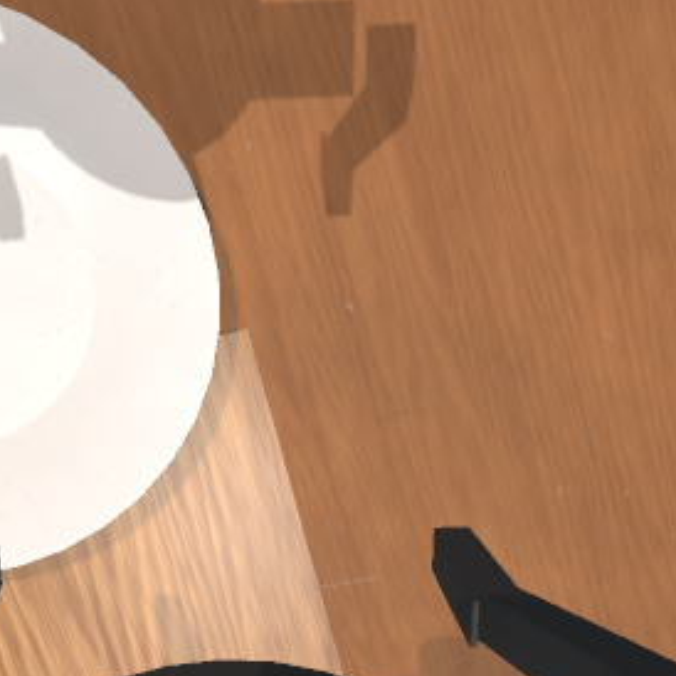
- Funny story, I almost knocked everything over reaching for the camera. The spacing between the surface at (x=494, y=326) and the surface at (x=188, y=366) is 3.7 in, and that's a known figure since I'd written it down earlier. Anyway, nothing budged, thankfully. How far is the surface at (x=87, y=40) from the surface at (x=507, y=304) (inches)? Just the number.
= 5.6
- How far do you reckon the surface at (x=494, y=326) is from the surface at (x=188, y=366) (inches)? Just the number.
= 3.7
